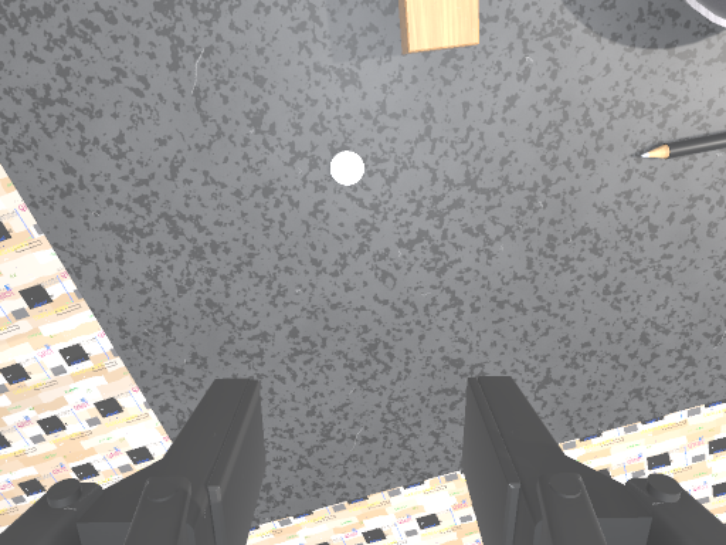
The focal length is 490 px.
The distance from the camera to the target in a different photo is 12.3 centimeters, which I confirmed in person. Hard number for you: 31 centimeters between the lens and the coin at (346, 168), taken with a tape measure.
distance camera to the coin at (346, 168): 31 centimeters
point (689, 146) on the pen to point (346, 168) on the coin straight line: 21 centimeters
